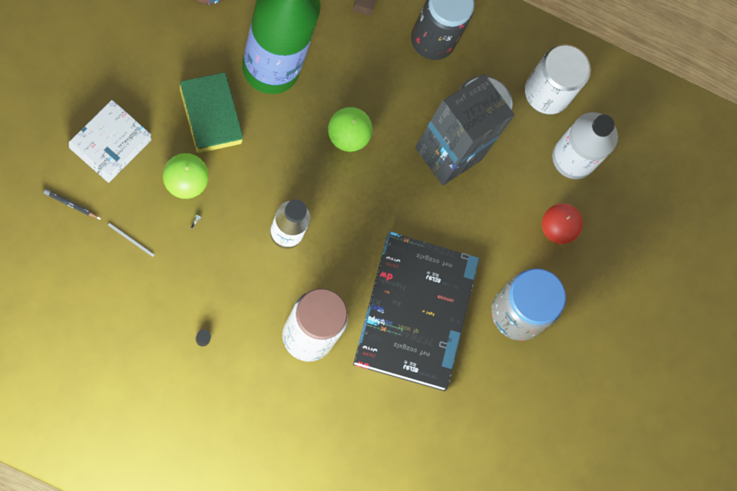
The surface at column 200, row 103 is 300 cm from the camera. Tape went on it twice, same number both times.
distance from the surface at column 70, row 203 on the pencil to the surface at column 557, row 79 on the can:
93 cm
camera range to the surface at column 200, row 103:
300 cm
